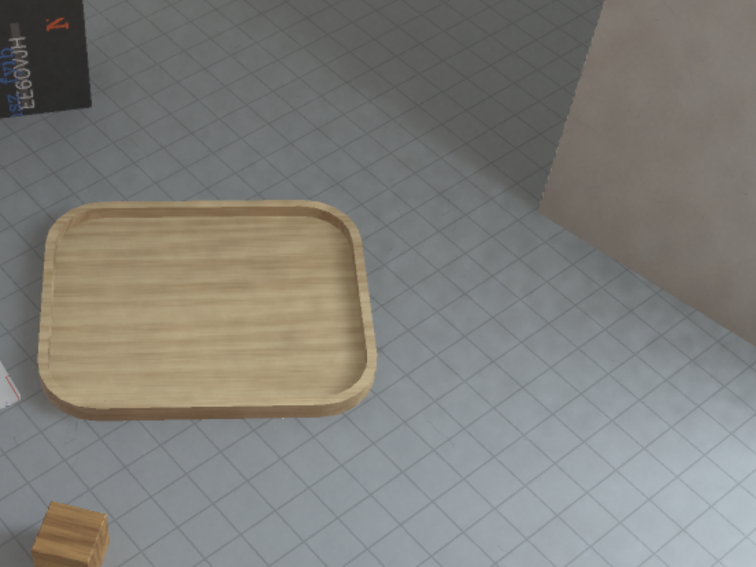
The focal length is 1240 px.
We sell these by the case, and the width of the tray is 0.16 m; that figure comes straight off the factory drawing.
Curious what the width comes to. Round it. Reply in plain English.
The physical width of the tray comes out to 0.16 m.
